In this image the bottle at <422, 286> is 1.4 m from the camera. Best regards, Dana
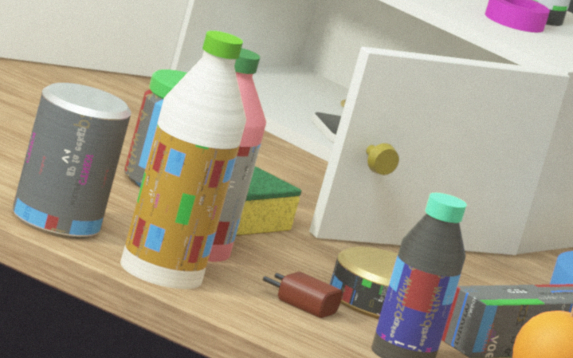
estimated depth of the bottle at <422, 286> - 1.4 m
